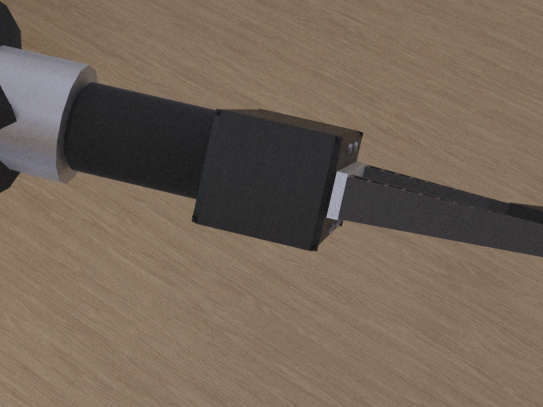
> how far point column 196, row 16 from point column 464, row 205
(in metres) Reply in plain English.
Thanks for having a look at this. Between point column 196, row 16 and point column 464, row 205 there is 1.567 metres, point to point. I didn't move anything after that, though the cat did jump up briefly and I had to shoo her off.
Straight line: 1.567 metres.
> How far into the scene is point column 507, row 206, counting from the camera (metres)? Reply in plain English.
The depth is 0.521 metres.
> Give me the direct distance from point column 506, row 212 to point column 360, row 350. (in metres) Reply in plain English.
Straight line: 1.019 metres.
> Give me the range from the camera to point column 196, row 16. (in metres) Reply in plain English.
It's 1.987 metres away.
